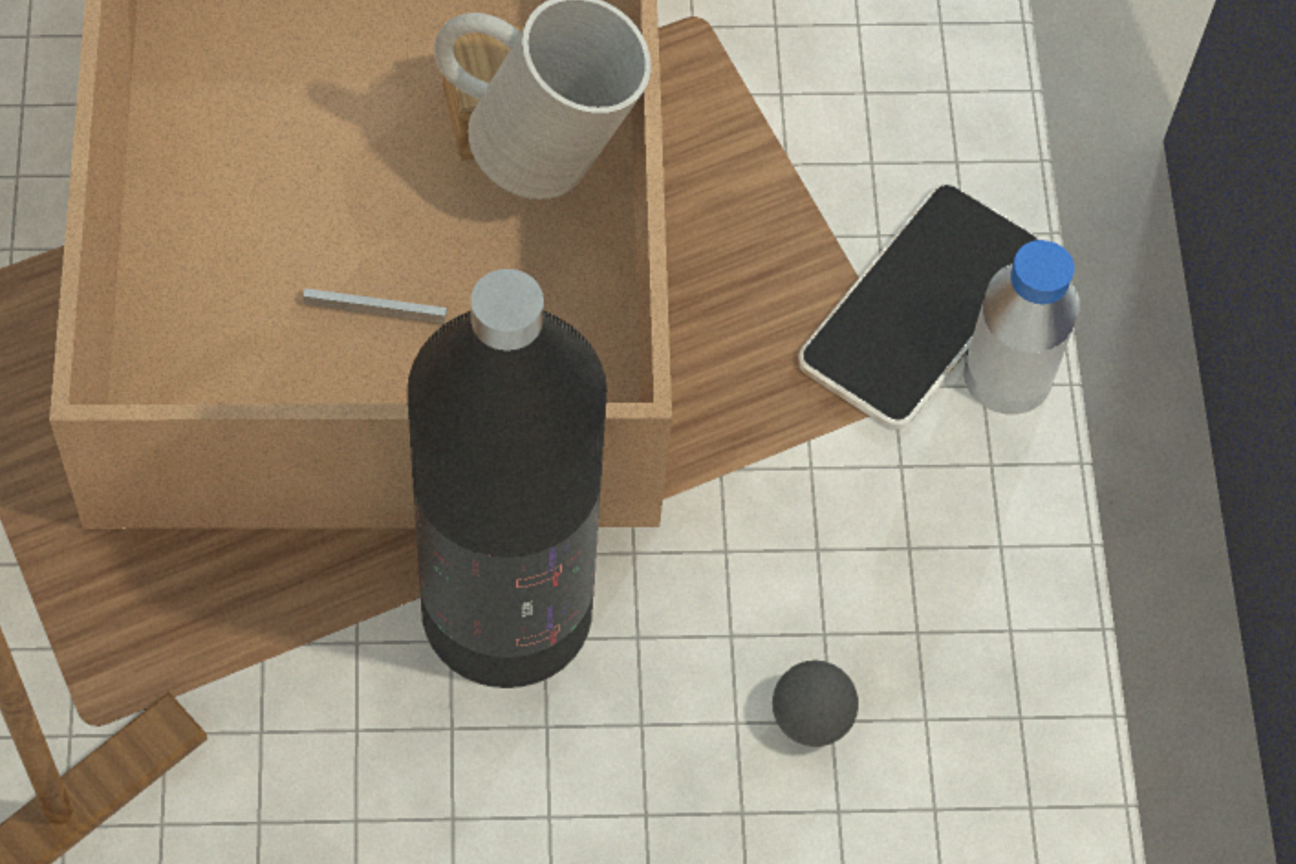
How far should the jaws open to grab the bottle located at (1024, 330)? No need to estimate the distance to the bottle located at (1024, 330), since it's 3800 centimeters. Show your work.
3800 centimeters can't be right, so I'll go by the picture.
Depth ≈ 141.0 cm
Endpoints: (979, 312), (1068, 341)
Apparent span = sqrt((1068 - 979)^2 + (341 - 312)^2) = 94 px
Focal length ≈ 2770 px
Actual span = depth * apparent span / focal length = 141.0 * 94 / 2770 = 4.8 cm
